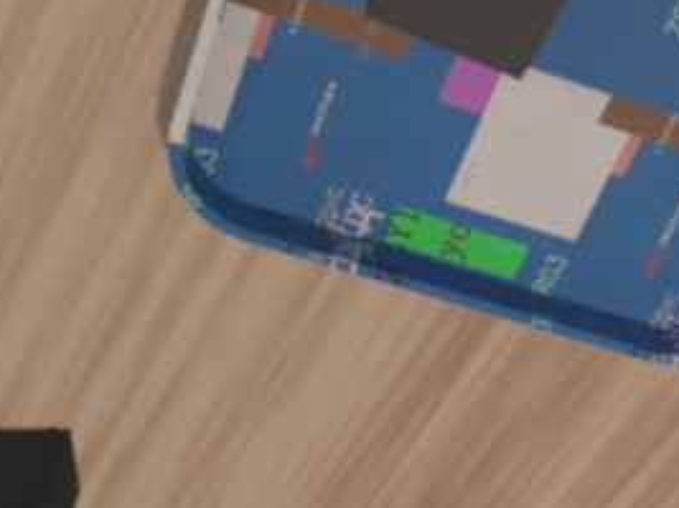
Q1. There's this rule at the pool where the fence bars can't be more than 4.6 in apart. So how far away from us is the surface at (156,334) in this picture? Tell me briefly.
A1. 14.3 in or so.

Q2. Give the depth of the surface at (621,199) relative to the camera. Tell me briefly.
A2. Estimated at 12.7 in.

